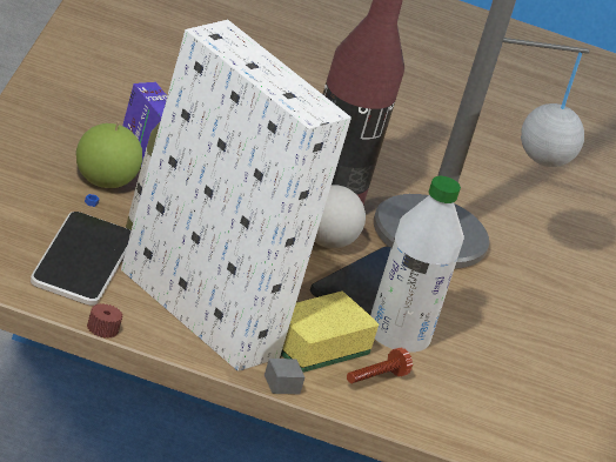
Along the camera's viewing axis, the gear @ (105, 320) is 3.84 metres out.
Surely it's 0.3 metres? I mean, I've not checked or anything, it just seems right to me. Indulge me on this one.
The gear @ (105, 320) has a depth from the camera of 3.84 metres.
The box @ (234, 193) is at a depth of 3.8 metres.
